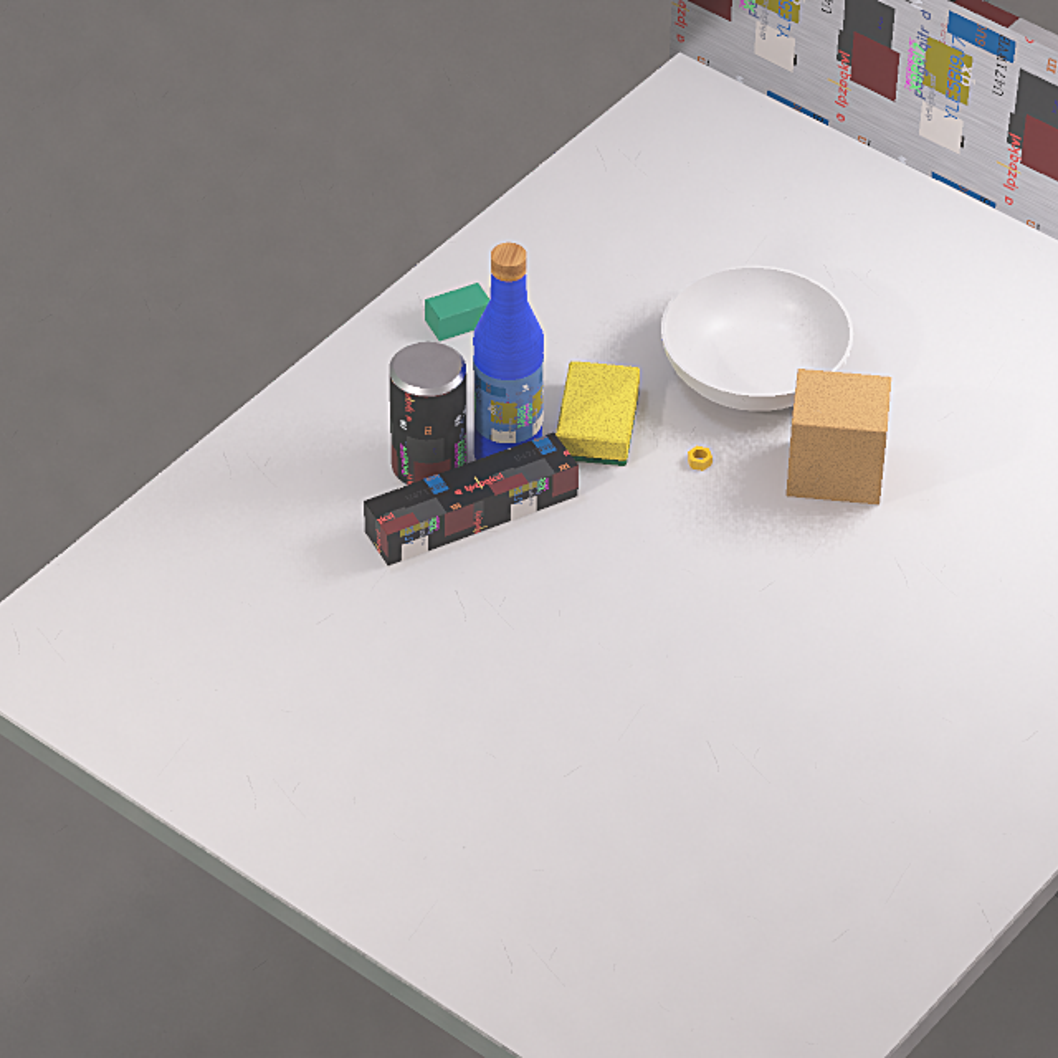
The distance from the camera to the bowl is 3.45 meters.
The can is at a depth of 3.25 meters.
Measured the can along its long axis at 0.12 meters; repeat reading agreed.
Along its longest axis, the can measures 0.12 meters.
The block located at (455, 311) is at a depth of 3.51 meters.
